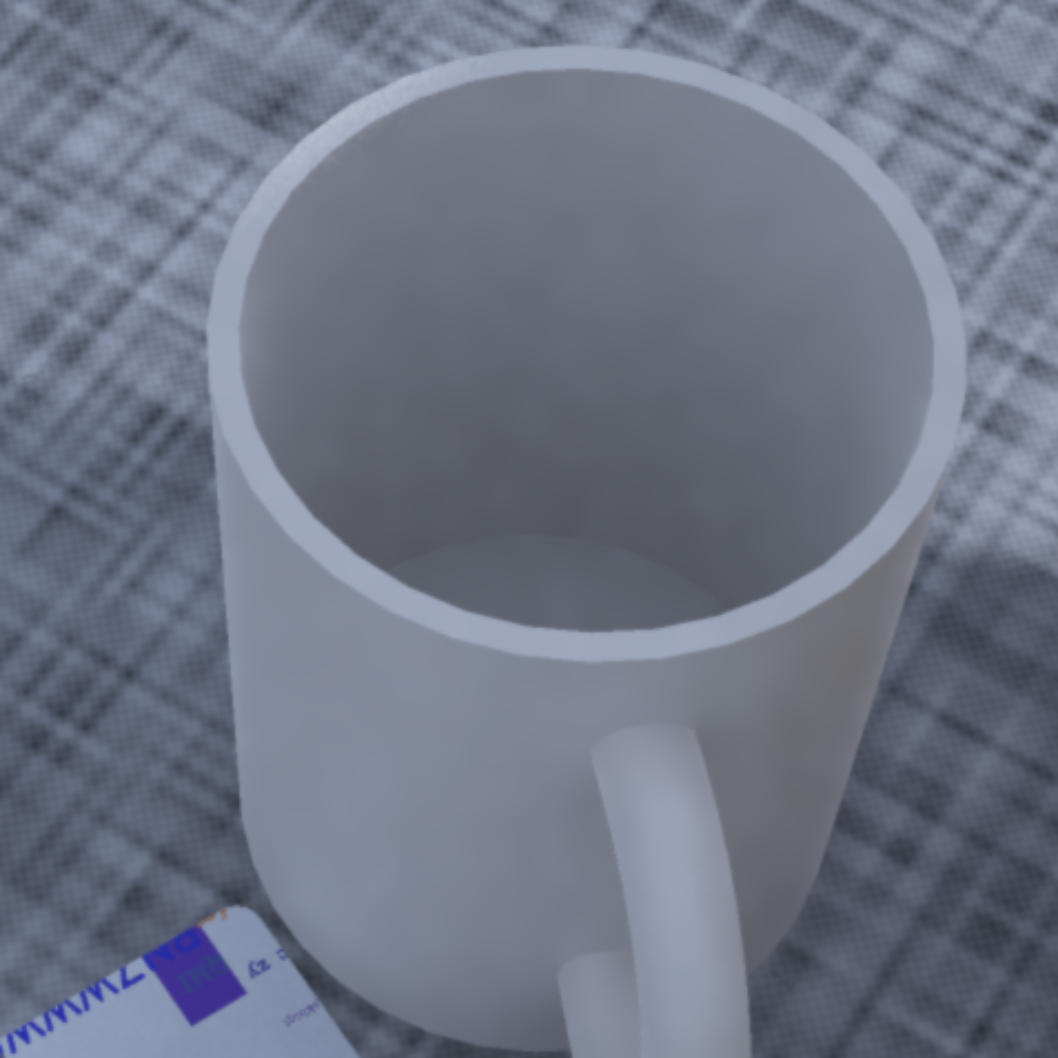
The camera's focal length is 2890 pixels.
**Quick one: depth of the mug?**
34.1 centimeters

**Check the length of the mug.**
10.9 centimeters

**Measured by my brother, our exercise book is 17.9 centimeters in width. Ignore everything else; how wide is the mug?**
6.8 centimeters

